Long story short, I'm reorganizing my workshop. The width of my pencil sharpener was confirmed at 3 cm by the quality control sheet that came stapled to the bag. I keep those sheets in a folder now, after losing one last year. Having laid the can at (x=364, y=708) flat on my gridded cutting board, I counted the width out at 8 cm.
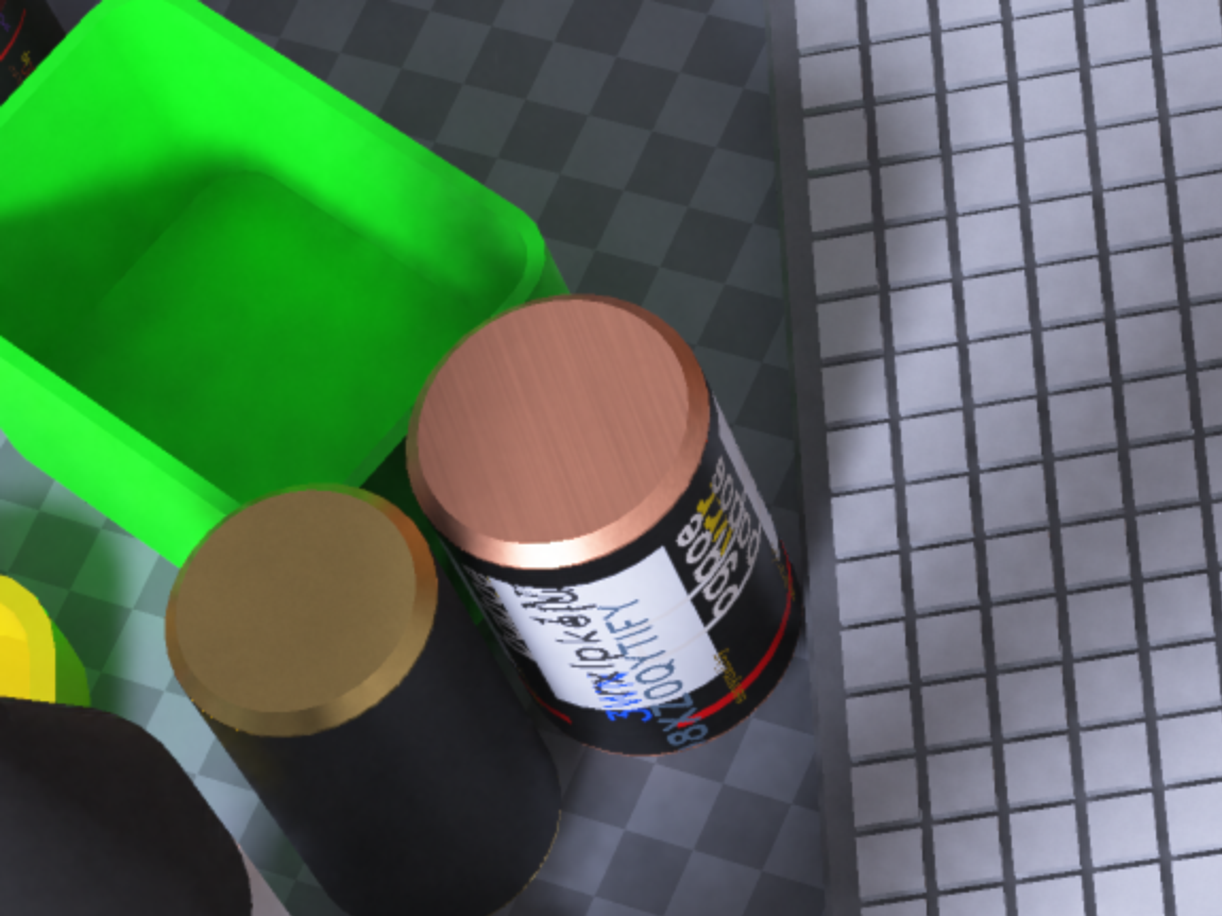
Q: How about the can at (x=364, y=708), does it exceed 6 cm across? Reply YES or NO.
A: YES
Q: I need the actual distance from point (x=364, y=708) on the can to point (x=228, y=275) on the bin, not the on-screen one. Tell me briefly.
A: It comes to 30 cm.
